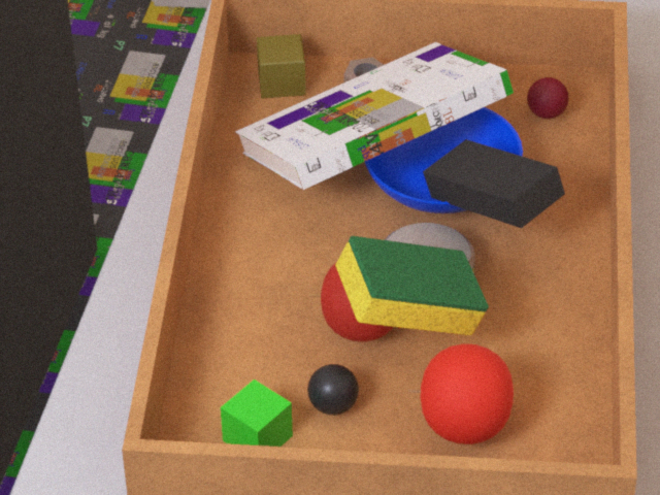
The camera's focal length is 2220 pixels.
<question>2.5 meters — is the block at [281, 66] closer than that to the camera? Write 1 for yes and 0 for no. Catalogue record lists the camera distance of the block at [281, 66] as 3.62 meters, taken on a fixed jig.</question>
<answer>0</answer>
